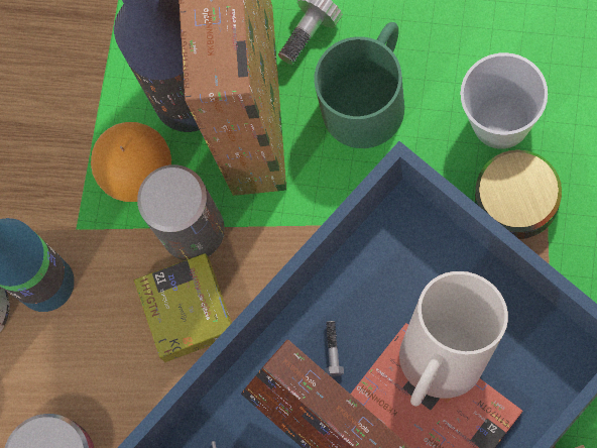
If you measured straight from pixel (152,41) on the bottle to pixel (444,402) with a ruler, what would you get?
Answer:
approx. 0.44 m
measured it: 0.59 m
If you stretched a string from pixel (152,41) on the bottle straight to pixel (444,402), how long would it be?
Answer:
0.59 m
